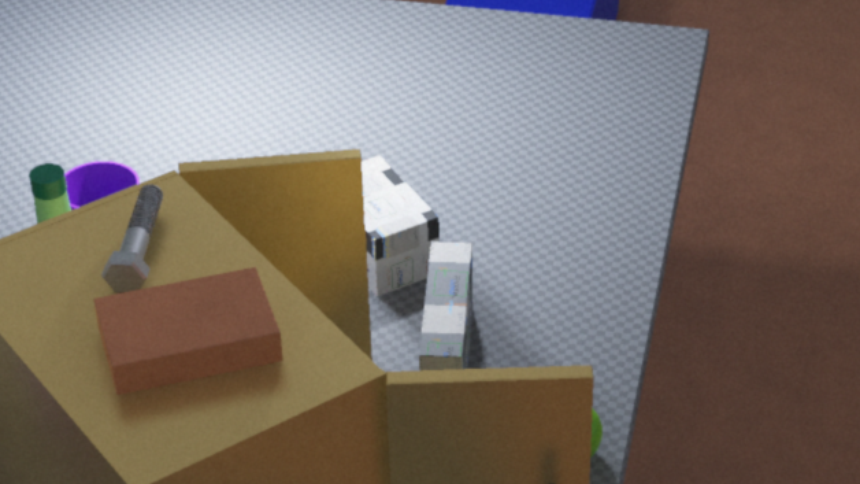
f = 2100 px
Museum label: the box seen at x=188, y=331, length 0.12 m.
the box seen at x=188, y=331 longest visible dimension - 0.12 m
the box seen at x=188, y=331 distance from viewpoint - 1.48 m
